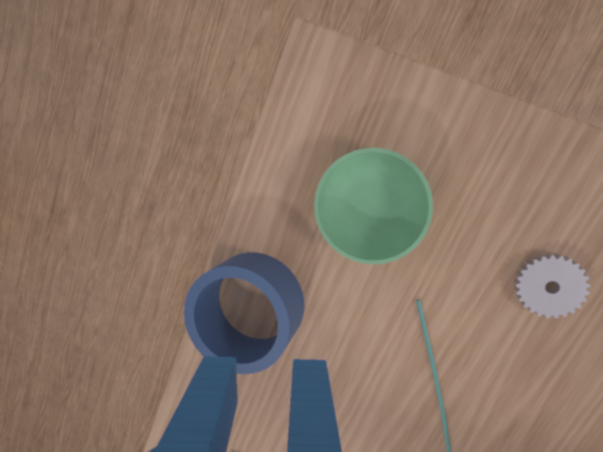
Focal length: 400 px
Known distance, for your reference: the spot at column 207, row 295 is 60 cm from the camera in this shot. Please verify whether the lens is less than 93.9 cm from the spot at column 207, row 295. Yes
